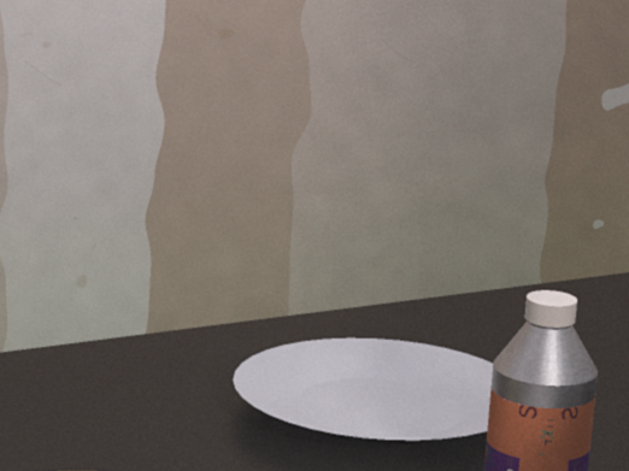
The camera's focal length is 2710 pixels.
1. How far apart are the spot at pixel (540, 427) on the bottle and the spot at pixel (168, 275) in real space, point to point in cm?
56 cm
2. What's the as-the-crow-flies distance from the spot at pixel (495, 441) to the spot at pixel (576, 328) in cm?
41 cm
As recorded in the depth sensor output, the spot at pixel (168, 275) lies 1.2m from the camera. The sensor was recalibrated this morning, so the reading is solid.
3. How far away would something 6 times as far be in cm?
720 cm
